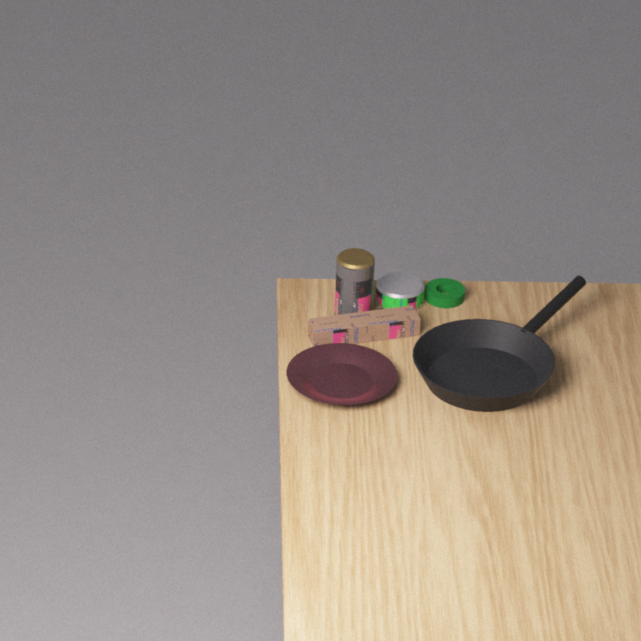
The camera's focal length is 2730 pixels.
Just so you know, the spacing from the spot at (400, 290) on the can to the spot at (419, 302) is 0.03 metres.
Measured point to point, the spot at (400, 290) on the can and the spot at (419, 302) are 0.03 metres apart.
